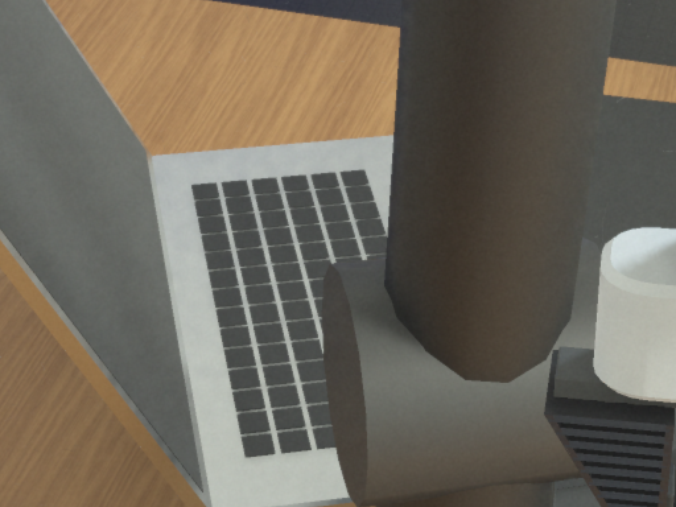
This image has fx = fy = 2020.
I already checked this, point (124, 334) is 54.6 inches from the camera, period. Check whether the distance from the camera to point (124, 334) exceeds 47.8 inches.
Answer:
Yes.
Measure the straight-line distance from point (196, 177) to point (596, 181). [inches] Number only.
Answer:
13.6
